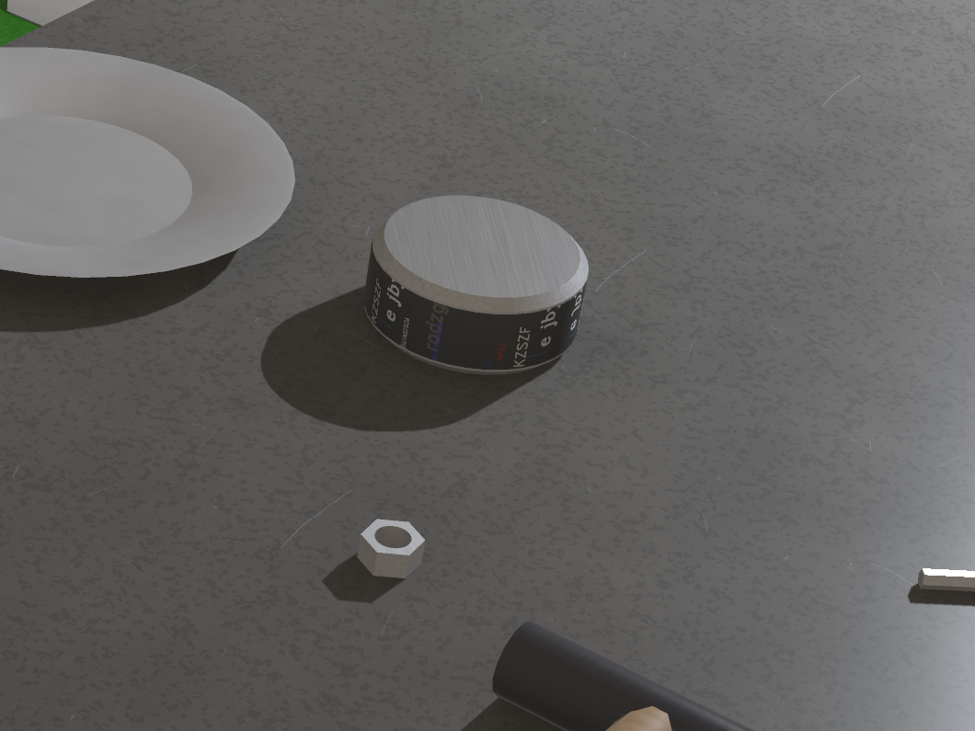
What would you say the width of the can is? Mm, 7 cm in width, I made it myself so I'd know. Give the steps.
Physical size = 7.0 cm (as stated)
There's nothing to calculate: the width is 7.0 cm.
